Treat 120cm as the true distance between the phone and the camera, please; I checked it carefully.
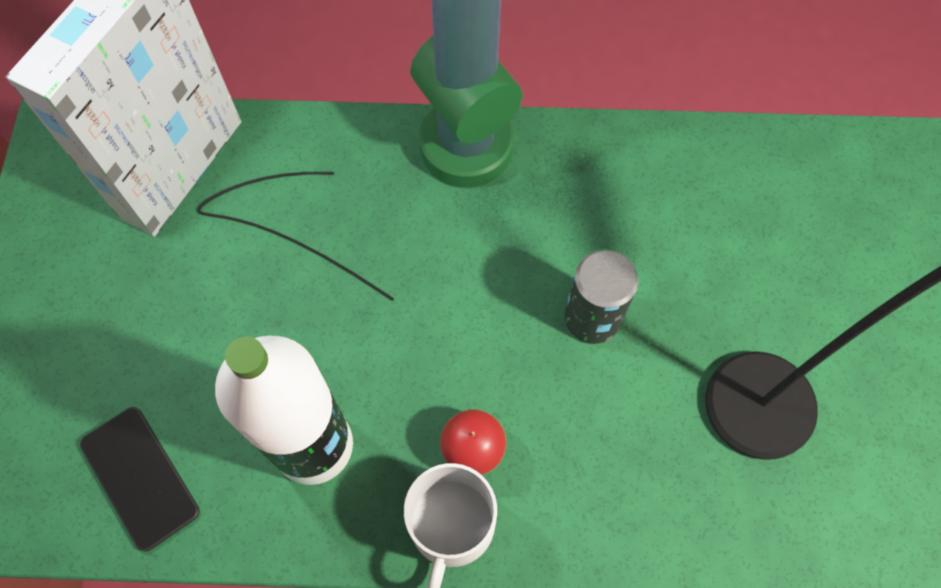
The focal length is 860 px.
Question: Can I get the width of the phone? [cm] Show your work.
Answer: Distance from the camera = 120.0 cm (from the question)
Opposite edges: (109, 497), (171, 460)
Apparent size = sqrt((171 - 109)^2 + (497 - 460)^2) = 72 px
Real size = distance from the camera * apparent size / focal length = 120.0 * 72 / 860 = 10.0 cm
